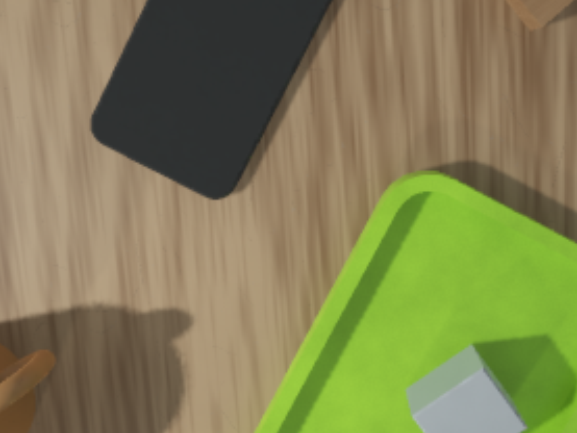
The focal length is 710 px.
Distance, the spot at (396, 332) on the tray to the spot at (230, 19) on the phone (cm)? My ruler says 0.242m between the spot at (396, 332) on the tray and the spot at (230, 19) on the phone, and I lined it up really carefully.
24.2 cm.
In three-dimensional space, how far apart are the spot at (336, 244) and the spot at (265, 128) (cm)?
9.5 cm.
